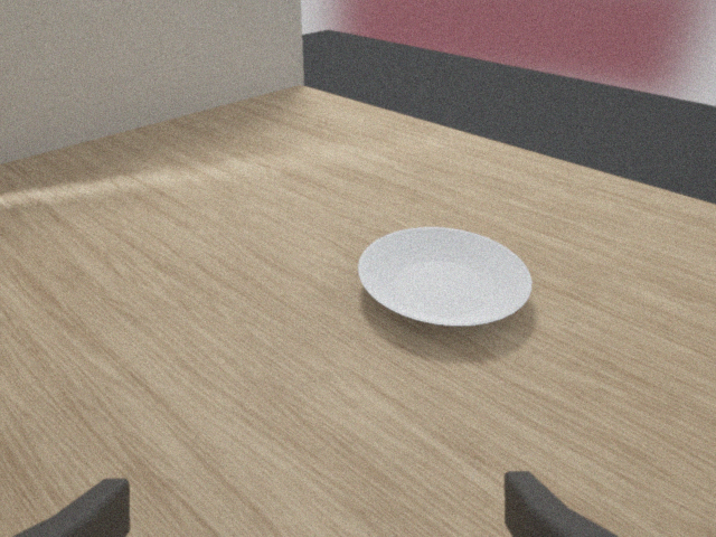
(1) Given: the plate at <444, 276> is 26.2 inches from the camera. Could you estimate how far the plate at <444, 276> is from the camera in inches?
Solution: 26.2
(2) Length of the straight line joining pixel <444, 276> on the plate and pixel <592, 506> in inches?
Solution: 12.4
